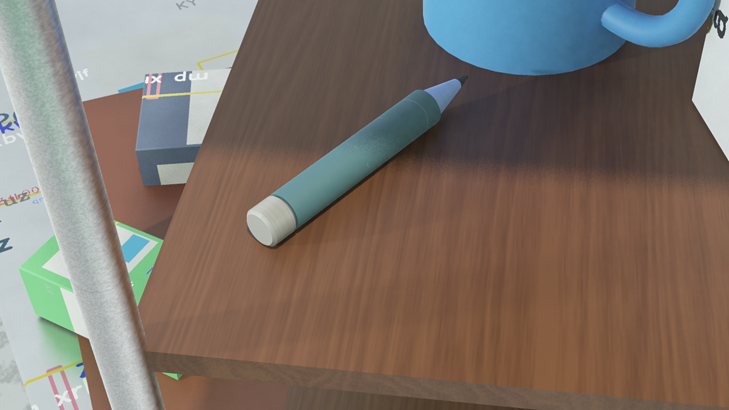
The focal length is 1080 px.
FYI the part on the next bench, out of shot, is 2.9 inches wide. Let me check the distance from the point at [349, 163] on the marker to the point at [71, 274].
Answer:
Around 3.7 inches
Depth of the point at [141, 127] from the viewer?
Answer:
Around 25 inches
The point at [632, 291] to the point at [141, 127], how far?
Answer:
Around 16 inches
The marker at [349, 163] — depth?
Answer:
Around 12.5 inches
